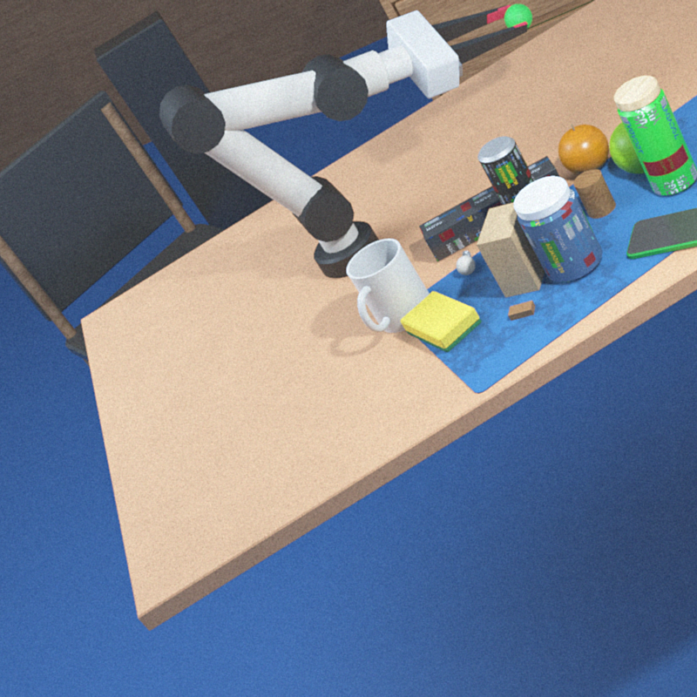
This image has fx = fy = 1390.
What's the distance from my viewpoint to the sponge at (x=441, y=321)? Estimated at 1.76m.
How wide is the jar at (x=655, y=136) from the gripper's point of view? Looks like 0.06m.
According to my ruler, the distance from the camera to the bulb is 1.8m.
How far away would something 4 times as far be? That would be 7.2m.
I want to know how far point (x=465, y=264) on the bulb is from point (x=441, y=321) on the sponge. Straight line: 0.12m.
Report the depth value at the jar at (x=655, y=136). The depth is 1.68m.
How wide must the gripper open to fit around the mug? 0.09m
